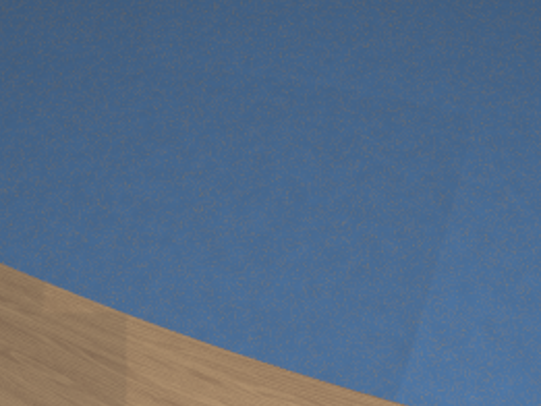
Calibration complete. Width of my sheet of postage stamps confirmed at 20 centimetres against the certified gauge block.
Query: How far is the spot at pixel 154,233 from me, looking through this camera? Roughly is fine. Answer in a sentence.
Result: The camera is 179 centimetres from the spot at pixel 154,233.
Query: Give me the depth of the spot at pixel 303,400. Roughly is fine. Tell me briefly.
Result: Roughly 52 centimetres.
